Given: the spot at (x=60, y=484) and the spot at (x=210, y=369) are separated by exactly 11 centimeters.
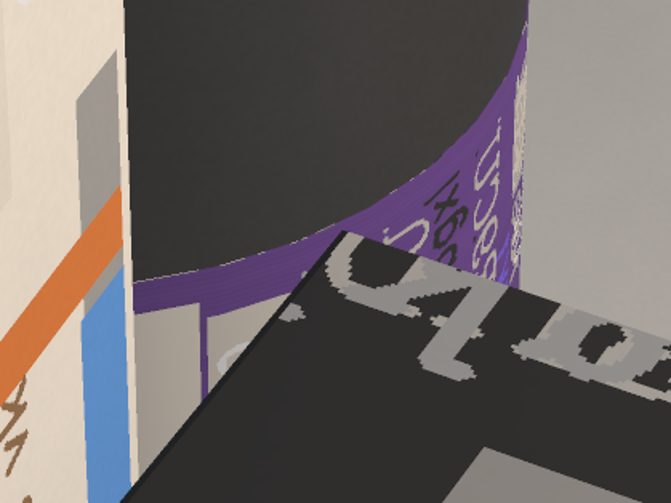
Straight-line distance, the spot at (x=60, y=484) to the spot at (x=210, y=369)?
The answer is 11 centimeters.
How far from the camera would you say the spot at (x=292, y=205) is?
The depth is 55.4 centimeters.
